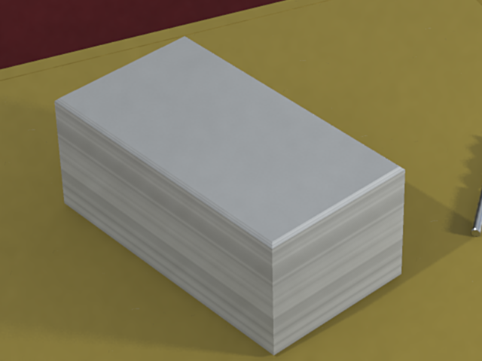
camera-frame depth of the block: 0.62 m.
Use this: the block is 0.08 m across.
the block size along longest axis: 0.13 m.
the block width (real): 0.08 m.
